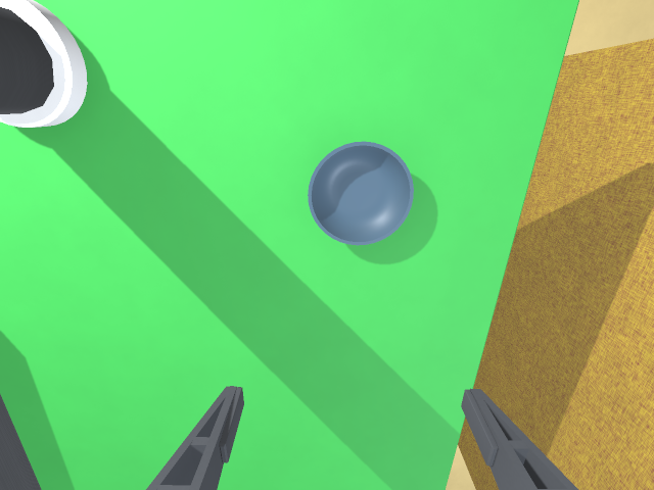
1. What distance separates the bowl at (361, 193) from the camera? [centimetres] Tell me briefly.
Estimated at 29.7 cm.
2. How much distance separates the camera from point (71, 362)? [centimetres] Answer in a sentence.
The depth is 36.7 cm.
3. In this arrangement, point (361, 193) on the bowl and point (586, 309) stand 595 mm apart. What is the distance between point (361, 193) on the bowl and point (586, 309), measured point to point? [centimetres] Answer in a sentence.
I get 59.5 cm.
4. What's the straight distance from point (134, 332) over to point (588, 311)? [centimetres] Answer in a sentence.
It comes to 72.9 cm.
